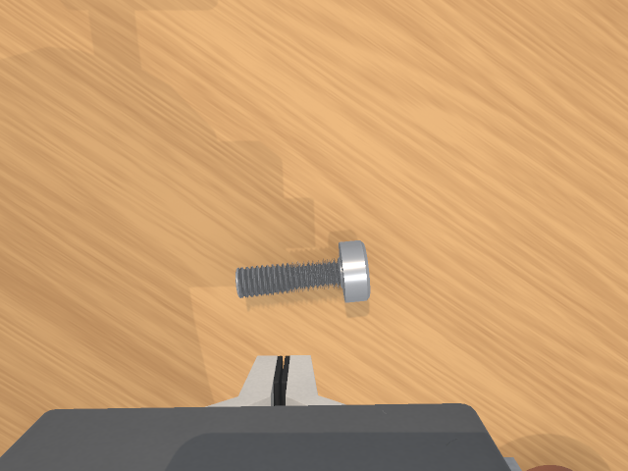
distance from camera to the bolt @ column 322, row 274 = 232 millimeters
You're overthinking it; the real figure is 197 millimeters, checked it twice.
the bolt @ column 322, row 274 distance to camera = 197 millimeters
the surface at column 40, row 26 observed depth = 202 millimeters
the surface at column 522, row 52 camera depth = 205 millimeters
